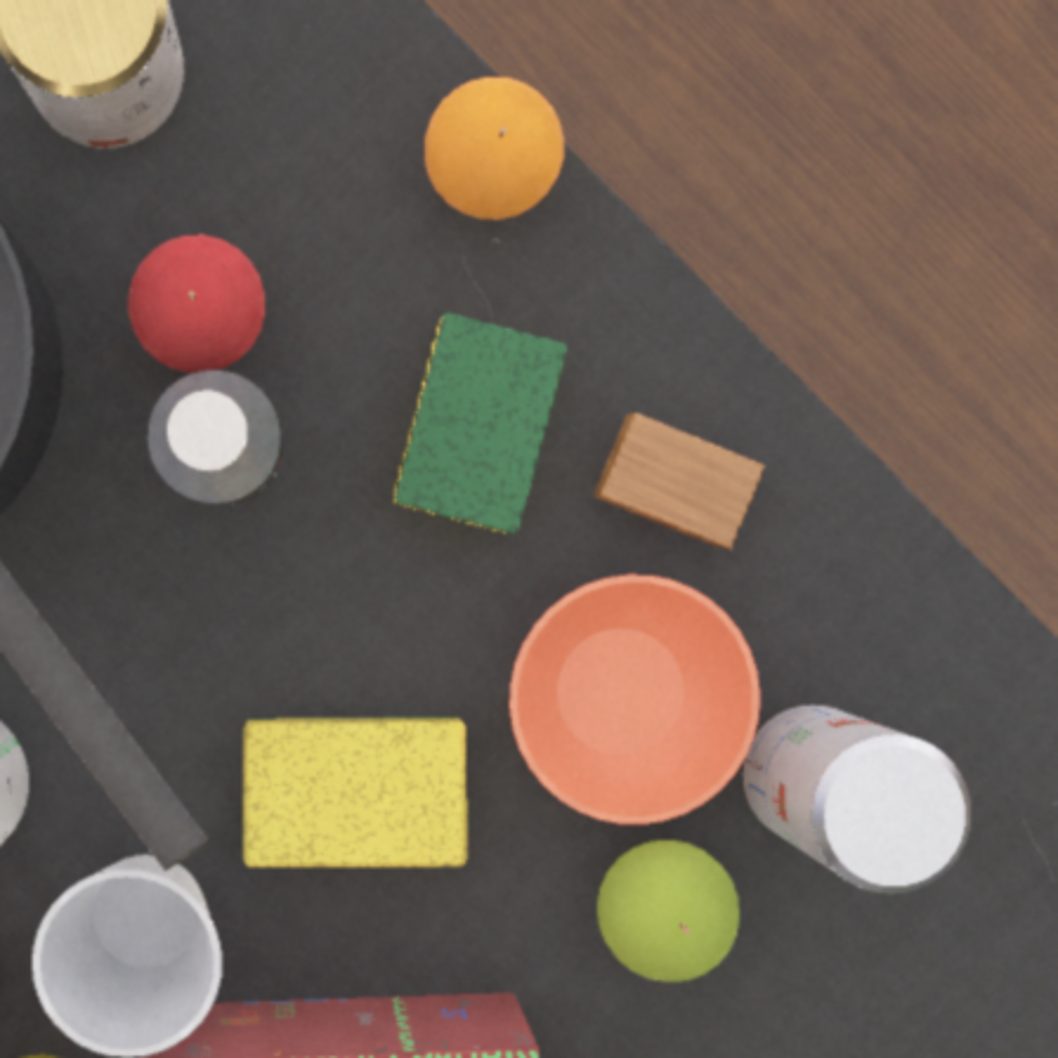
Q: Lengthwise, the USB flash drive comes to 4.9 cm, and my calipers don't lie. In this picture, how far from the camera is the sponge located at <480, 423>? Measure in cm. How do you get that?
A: Real size ≈ 9.1 cm
Edges: (453, 519), (504, 329)
Size in pixels = sqrt((504 - 453)^2 + (519 - 329)^2) = 197 px
Focal length ≈ 1750 px
Distance = focal length * real size / size in pixels = 1750 * 9.1 / 197 = 80.8 cm
